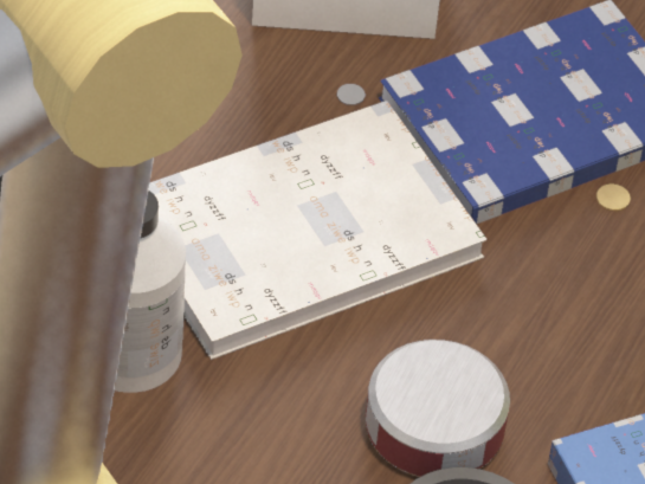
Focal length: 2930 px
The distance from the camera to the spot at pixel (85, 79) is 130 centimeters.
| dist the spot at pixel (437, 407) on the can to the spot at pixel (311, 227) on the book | 17 centimeters |
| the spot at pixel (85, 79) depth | 130 centimeters |
